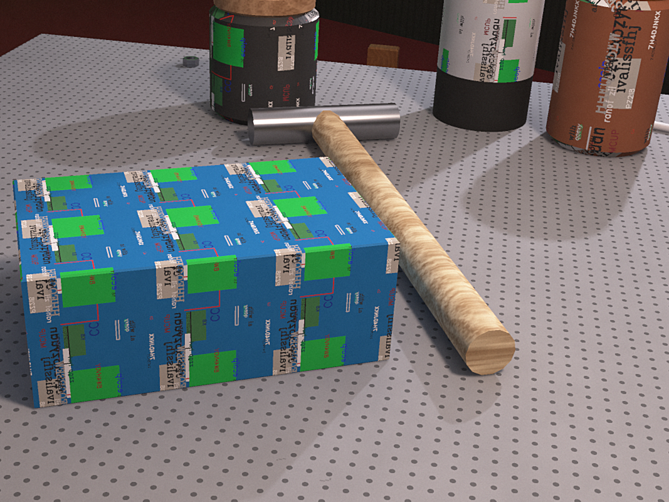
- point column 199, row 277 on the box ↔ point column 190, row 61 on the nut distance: 0.498 m.
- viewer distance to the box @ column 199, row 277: 0.412 m.
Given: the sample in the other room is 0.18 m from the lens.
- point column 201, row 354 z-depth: 0.43 m.
